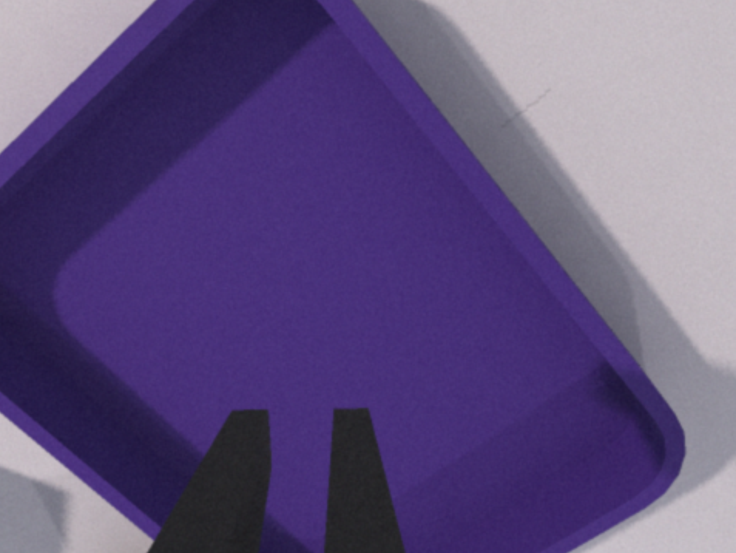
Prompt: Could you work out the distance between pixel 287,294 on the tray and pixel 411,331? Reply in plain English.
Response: Estimated: 38 mm.

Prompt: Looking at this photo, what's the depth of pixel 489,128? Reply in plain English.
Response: I'd say 170 mm.

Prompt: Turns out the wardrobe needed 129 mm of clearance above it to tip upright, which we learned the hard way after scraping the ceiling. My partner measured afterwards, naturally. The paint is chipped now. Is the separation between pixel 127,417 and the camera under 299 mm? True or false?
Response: true

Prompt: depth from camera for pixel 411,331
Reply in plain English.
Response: Its depth is about 191 mm.

